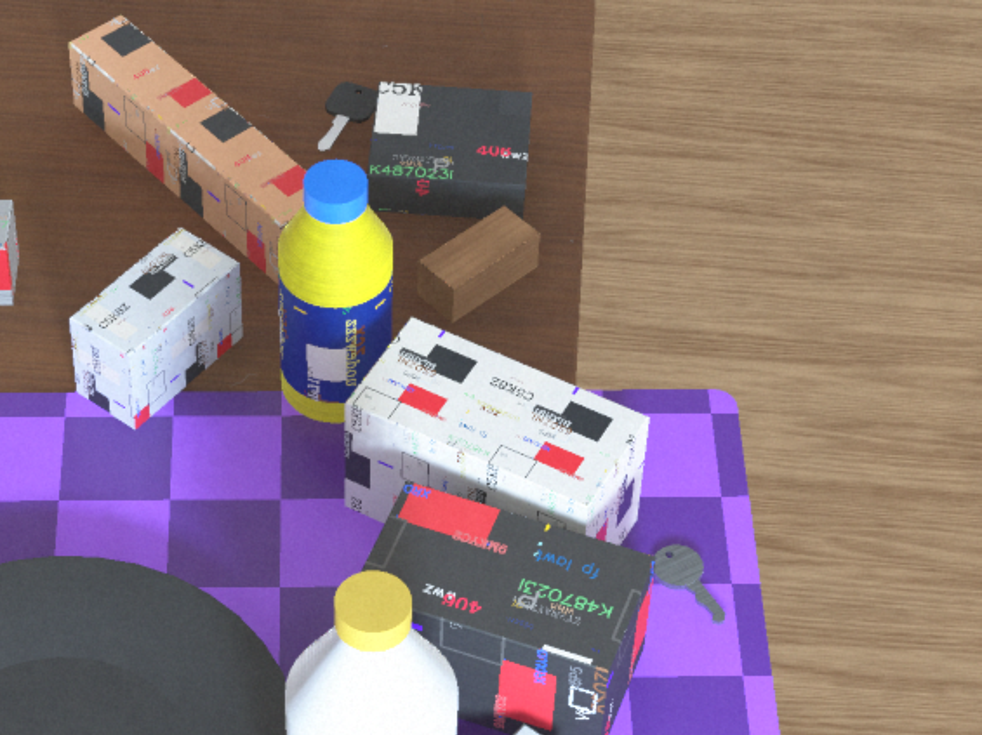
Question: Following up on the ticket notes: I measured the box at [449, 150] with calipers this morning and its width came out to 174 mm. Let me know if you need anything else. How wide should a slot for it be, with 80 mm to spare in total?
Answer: 254 mm

